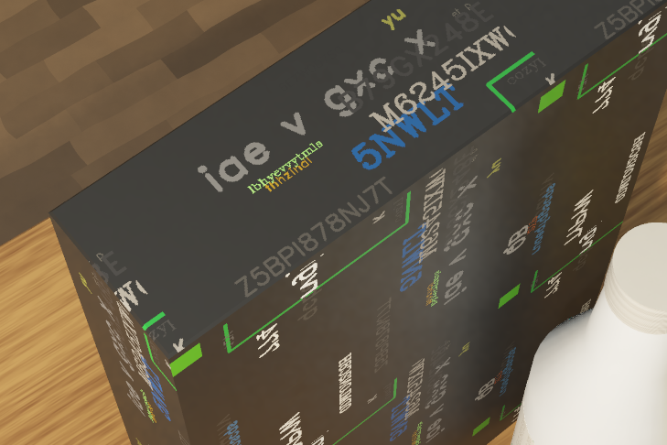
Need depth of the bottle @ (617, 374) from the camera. Around 48.5 cm.
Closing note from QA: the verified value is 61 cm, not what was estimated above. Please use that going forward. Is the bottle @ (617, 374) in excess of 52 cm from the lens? Yep.
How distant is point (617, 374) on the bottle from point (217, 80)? Around 131.1 cm.
